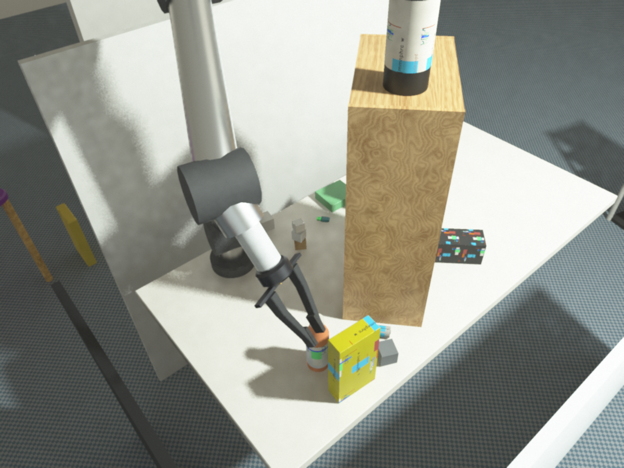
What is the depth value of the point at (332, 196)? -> around 148.9 cm
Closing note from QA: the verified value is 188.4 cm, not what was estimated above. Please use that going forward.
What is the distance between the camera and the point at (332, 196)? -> 188.4 cm
